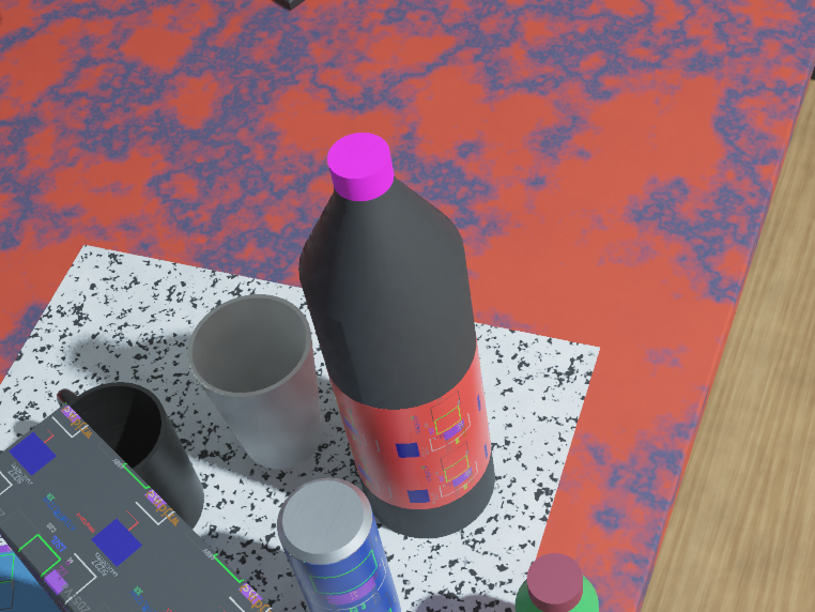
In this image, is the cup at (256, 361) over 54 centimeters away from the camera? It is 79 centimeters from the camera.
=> Yes
